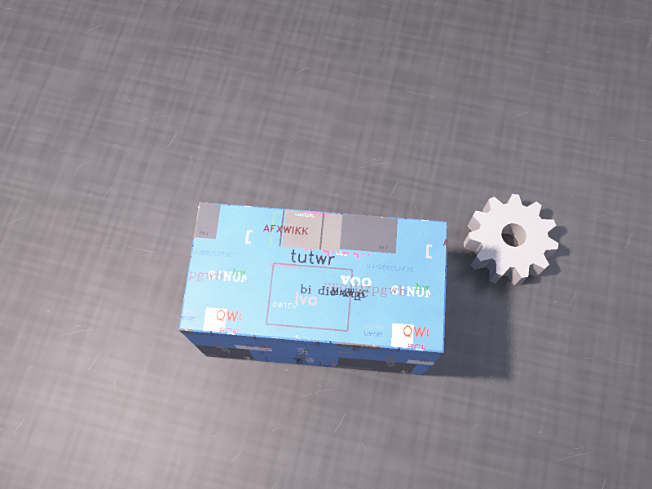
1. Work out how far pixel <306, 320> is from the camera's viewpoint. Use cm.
33 cm
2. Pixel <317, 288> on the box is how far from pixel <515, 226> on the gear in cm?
14.7 cm
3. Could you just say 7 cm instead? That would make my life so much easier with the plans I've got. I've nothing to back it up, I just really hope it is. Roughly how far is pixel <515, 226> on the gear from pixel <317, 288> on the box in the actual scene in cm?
14.7 cm
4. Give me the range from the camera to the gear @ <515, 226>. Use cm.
41.4 cm
